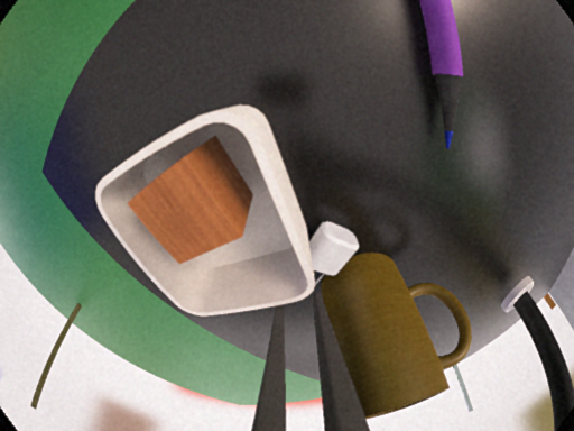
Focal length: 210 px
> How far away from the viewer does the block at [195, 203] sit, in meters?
about 0.077 m
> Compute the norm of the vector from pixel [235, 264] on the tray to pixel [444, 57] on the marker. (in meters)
about 0.179 m
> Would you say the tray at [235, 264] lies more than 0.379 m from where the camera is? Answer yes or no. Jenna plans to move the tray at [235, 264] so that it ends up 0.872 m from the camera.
no
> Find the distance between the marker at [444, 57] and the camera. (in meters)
about 0.066 m
